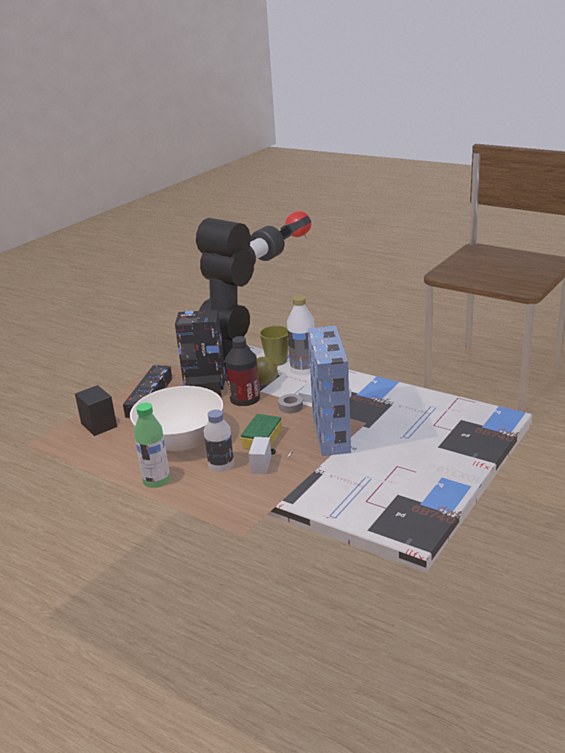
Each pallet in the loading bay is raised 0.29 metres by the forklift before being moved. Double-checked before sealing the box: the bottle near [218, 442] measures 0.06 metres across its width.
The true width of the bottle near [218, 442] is 0.06 metres.
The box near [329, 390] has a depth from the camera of 1.92 metres.
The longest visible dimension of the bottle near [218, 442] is 0.15 metres.
